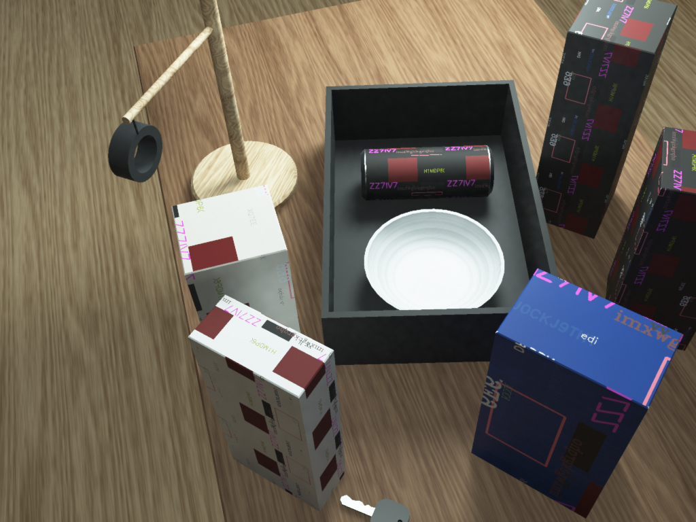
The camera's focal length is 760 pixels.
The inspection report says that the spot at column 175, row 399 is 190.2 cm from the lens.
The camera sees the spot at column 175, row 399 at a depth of 190.2 cm.
